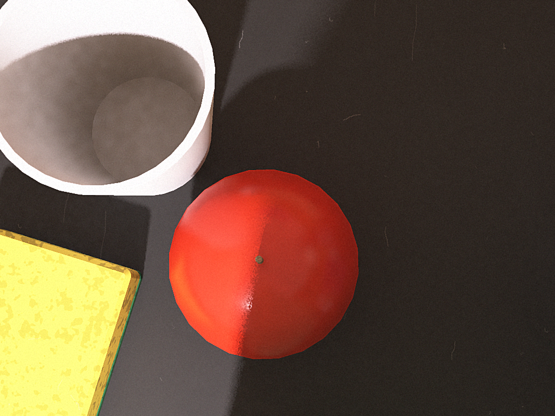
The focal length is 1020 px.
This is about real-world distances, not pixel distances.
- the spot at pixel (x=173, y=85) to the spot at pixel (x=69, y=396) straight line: 137 mm
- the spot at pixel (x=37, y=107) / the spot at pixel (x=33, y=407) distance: 118 mm
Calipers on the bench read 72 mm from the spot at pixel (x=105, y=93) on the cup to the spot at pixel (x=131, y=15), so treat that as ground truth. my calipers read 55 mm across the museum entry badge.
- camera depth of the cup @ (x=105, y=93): 432 mm
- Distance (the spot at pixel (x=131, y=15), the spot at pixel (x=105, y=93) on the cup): 72 mm
